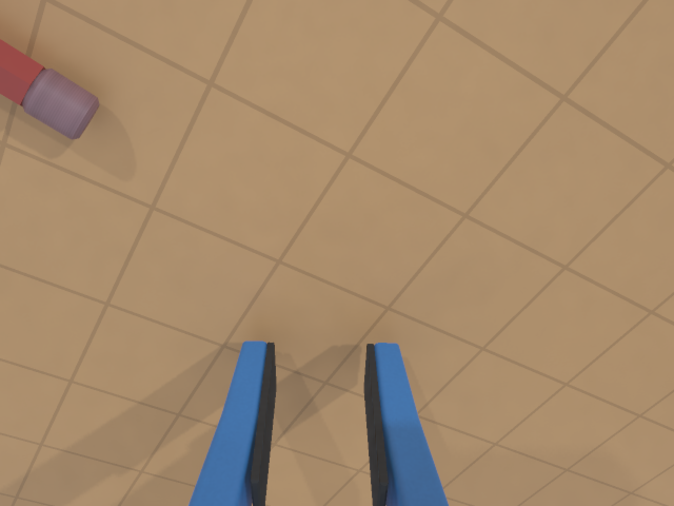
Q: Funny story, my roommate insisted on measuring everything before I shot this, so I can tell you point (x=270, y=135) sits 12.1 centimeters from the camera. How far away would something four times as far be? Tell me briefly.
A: Going by the figure you gave, it's 48.4 centimeters.
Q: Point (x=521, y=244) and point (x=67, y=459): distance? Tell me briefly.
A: A straight line from point (x=521, y=244) to point (x=67, y=459) would be 15.7 centimeters long.
